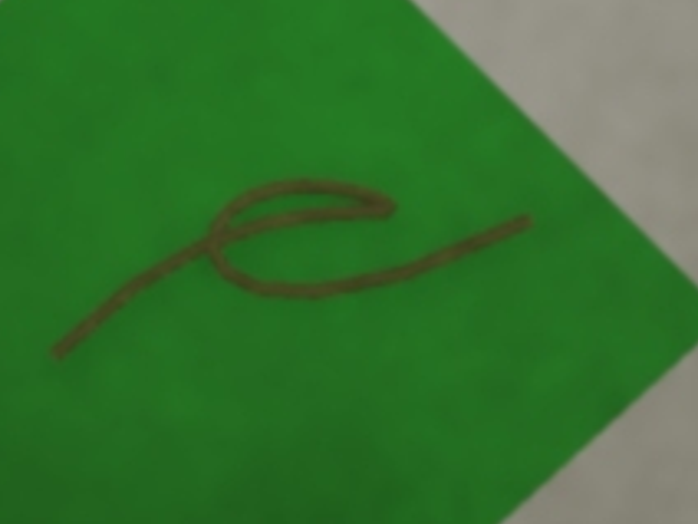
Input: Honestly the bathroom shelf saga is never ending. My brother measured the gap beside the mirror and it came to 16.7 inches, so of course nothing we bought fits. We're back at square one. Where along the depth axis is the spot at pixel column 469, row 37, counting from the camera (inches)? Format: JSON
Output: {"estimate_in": 12.9}
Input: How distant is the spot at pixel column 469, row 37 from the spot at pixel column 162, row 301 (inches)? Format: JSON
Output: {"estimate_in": 5.3}
